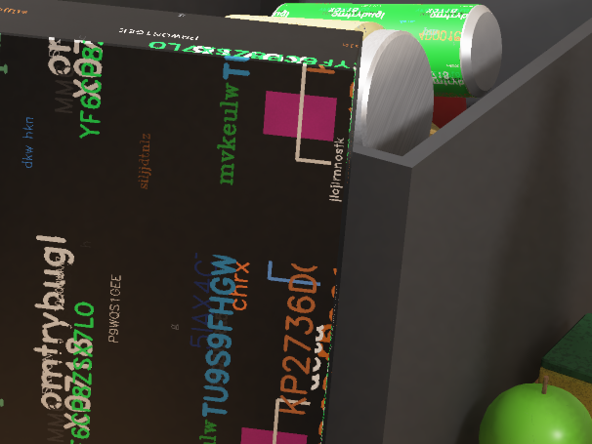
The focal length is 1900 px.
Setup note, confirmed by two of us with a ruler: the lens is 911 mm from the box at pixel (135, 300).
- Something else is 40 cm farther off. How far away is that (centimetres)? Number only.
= 131.1
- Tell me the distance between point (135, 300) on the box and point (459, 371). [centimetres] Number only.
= 25.1
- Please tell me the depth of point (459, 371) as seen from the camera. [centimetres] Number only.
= 108.9
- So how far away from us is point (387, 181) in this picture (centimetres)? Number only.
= 94.7
